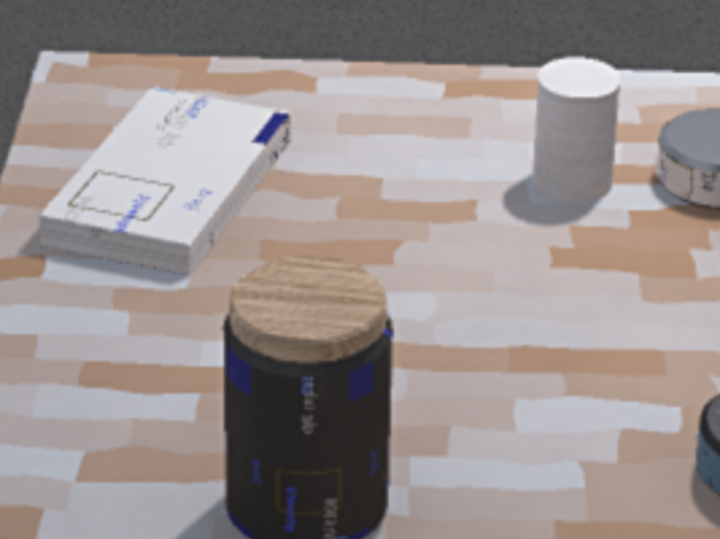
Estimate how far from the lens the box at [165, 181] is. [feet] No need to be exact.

5

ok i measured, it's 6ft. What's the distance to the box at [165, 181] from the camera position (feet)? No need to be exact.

6

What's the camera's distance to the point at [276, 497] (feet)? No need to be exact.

5

